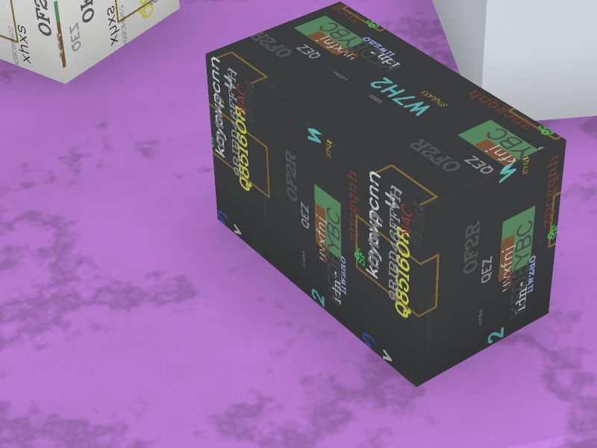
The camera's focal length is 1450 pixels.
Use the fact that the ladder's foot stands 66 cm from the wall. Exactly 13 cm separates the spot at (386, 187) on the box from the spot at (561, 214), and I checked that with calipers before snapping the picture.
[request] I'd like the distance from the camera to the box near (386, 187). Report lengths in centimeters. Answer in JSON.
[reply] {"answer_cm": 44.8}
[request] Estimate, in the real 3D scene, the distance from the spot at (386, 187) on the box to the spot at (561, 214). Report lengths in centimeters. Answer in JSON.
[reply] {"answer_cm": 13}
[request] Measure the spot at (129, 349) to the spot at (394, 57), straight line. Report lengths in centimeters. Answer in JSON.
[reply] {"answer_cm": 13.7}
